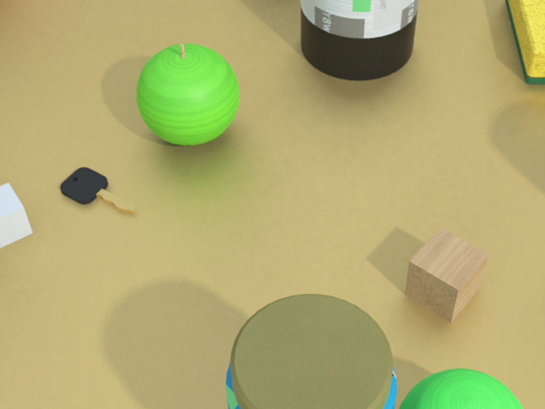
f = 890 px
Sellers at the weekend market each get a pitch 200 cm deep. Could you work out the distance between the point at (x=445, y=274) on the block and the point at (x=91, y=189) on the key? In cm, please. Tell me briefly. Just about 24.3 cm.
